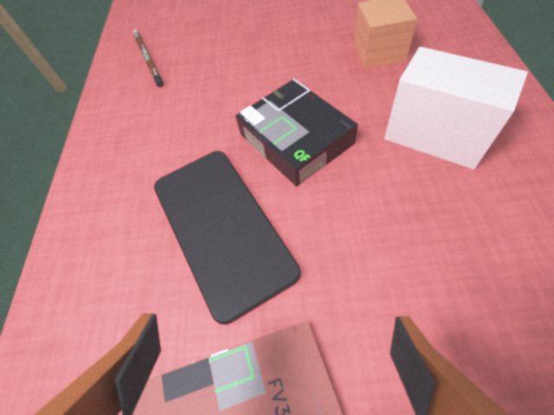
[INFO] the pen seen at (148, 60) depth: 16.5 inches
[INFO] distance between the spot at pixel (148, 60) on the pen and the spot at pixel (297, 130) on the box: 9.8 inches
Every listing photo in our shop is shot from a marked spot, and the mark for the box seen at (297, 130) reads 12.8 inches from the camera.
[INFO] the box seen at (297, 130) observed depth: 12.8 inches
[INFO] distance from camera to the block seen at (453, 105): 10.9 inches
